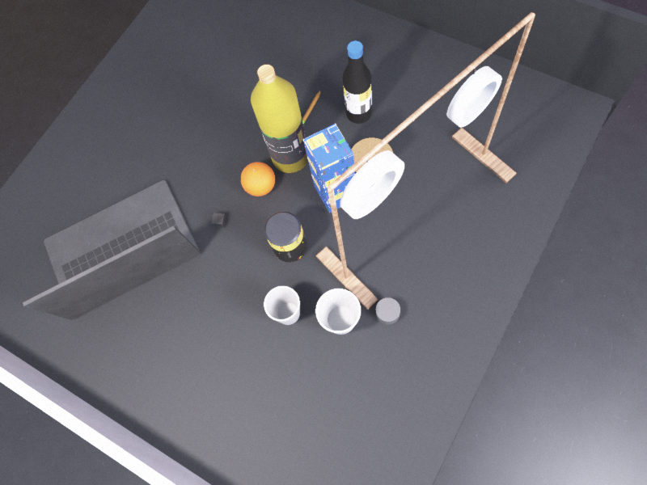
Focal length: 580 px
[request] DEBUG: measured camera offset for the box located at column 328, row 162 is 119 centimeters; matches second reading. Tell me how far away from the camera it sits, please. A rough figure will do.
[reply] 119 centimeters
